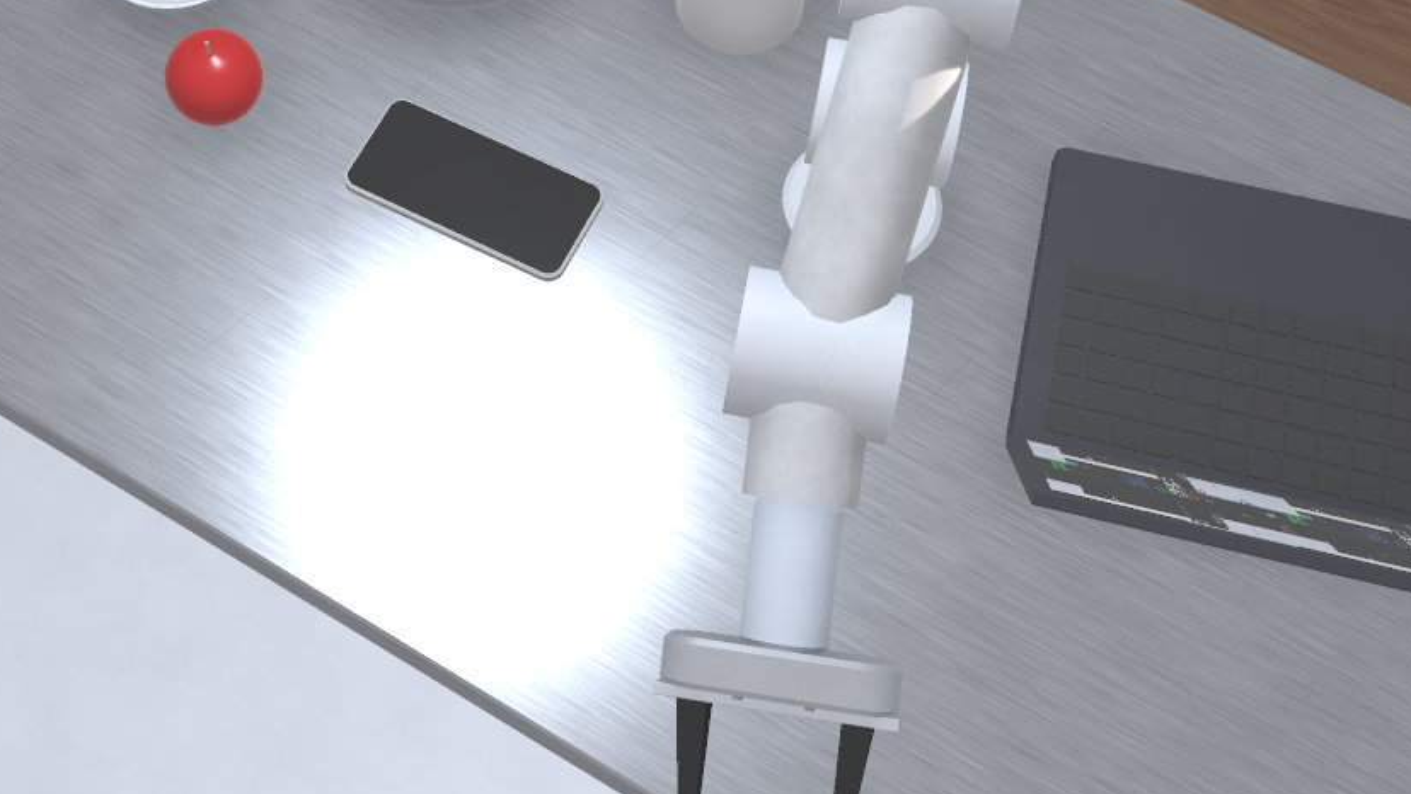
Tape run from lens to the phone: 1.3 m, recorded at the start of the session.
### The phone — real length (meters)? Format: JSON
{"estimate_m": 0.13}

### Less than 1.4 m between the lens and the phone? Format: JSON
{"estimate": true}

